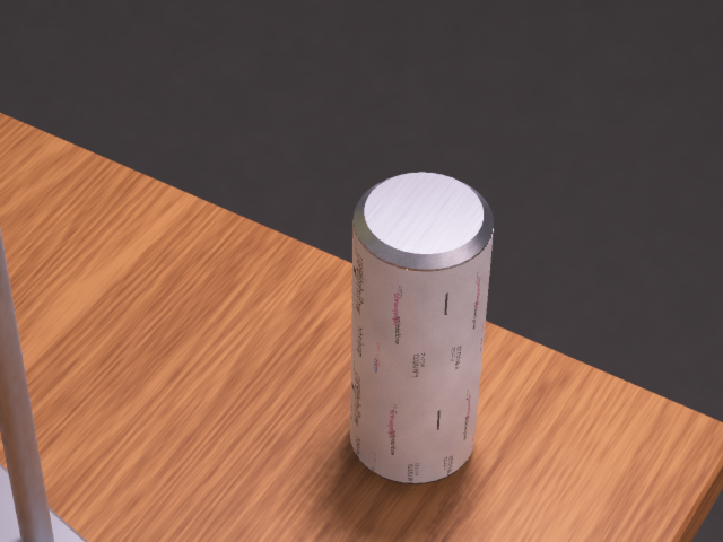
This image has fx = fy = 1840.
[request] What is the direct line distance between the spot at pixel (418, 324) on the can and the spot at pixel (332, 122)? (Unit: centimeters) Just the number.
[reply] 133.2
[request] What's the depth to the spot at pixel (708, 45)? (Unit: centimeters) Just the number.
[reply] 212
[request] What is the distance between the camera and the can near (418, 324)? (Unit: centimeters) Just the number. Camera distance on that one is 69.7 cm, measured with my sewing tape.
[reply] 69.7
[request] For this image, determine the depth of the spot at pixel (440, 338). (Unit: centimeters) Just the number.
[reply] 70.4
